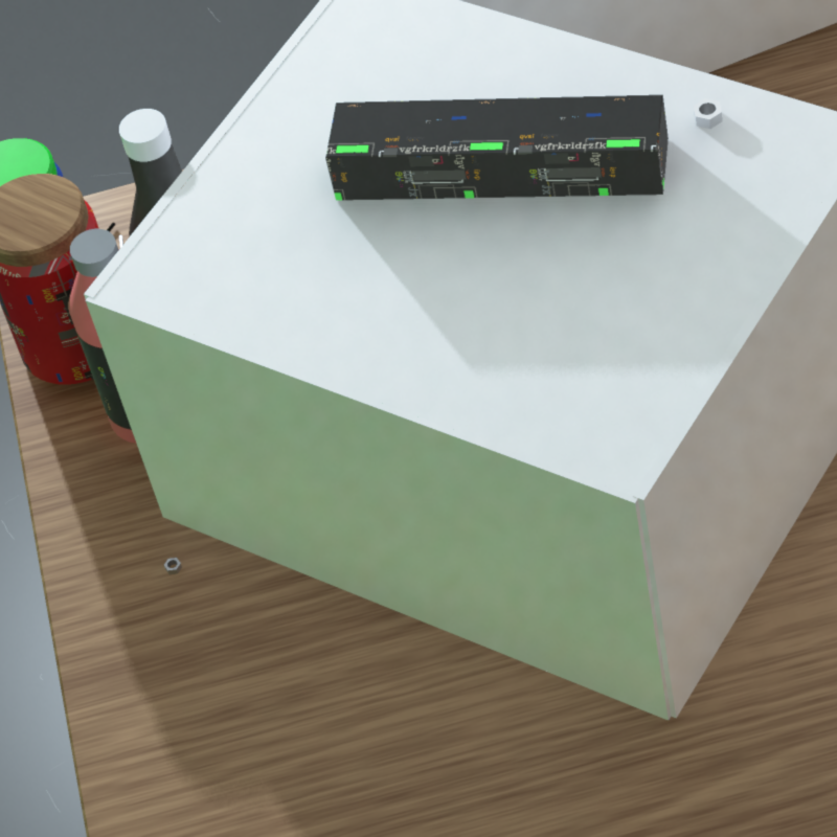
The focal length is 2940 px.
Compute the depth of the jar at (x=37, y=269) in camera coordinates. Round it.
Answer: About 1.9 m.
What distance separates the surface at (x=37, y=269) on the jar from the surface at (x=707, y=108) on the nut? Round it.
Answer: About 0.5 m.
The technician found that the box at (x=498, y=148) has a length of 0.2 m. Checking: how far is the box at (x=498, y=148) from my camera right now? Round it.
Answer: About 1.7 m.
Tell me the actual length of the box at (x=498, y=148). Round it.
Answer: 0.2 m.
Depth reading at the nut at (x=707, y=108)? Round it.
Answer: About 1.8 m.
